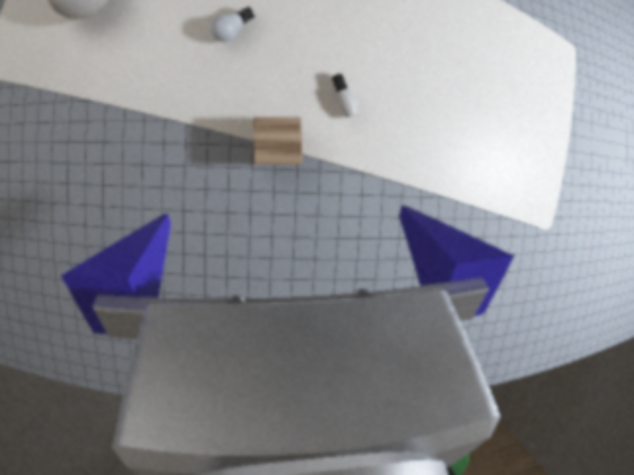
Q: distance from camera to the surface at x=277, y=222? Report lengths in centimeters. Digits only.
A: 27.7
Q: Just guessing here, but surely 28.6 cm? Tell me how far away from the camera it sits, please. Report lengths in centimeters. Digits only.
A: 27.7
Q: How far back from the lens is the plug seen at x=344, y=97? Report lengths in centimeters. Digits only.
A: 24.8
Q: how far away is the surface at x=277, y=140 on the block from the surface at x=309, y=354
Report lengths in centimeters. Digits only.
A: 17.9
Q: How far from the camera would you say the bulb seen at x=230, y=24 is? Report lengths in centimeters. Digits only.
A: 21.9
